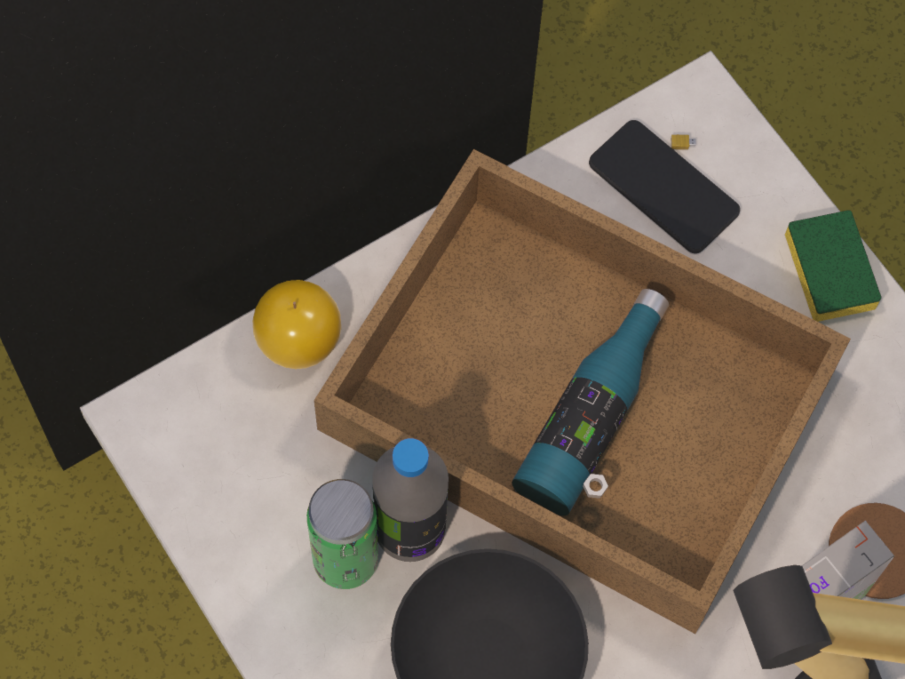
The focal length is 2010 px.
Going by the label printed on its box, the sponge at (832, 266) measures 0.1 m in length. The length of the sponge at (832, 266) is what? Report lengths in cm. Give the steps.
True size = 10.0 cm (your figure)
So the length is 10.0 cm.
